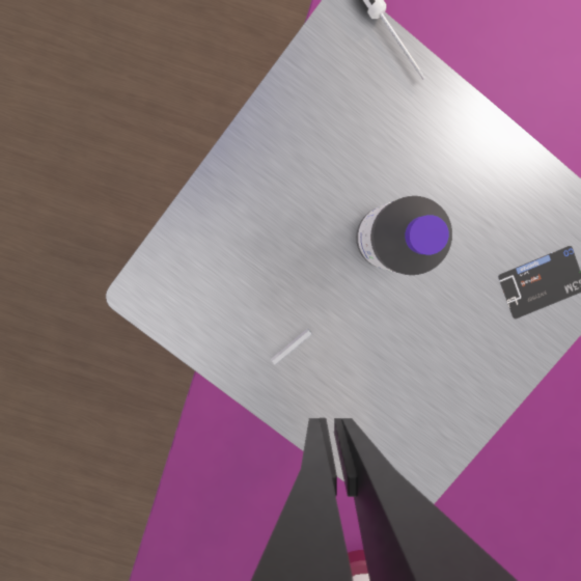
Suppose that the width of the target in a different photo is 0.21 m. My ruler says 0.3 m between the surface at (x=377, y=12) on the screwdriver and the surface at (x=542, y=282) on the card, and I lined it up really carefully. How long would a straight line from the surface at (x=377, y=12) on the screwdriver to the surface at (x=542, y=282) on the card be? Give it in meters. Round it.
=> 0.3 m
